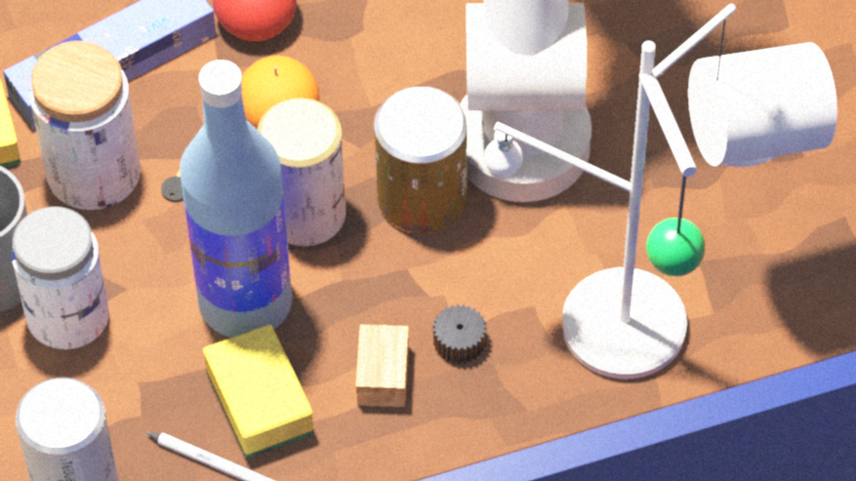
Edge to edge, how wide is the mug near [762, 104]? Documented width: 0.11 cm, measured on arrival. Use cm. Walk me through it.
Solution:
0.11 cm can't be right, so I'll go by the picture.
Distance from the camera: about 234.6 cm
Edge pixels: (691, 117), (834, 96)
Apparent span = sqrt((834 - 691)^2 + (117 - 96)^2) = 145 px
Focal length: about 3090 px
True span = distance from the camera * apparent span / focal length = 234.6 * 145 / 3090 = 11.0 cm
